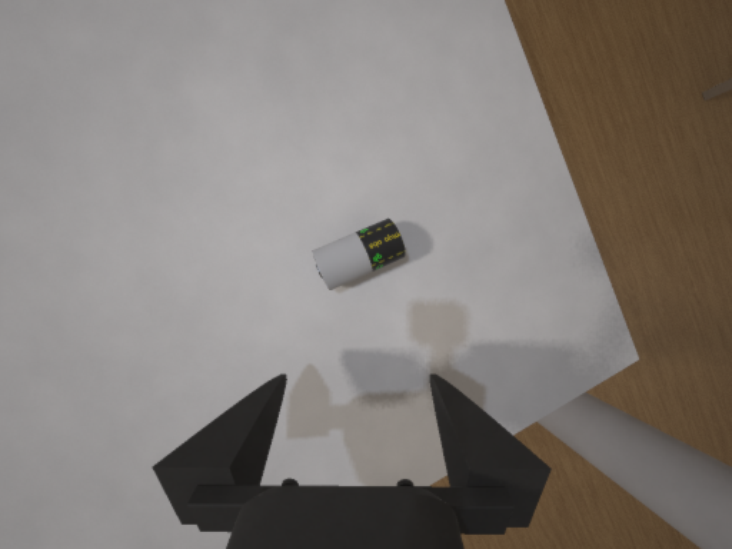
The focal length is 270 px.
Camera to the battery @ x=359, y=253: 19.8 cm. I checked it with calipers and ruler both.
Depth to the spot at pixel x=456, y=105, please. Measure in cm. 23.8 cm.
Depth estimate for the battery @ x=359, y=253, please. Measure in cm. 19.8 cm.
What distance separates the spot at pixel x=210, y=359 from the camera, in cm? 22 cm.
